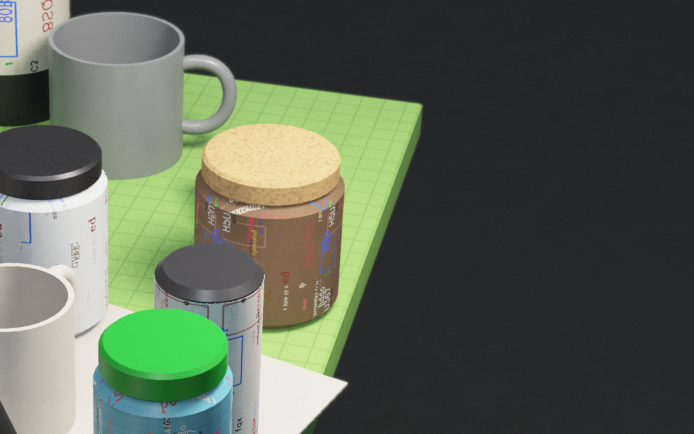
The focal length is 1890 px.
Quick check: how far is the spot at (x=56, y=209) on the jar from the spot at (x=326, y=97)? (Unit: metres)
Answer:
~0.4 m
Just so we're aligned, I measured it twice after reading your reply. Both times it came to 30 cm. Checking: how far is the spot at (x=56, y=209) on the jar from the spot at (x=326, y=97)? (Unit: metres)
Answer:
0.3 m
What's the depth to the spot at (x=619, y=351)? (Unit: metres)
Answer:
~2.045 m
